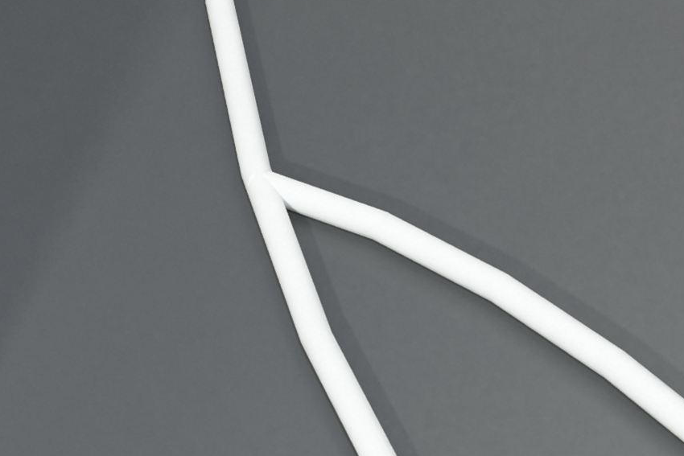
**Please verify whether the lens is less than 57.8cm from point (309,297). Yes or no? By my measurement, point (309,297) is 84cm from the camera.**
no

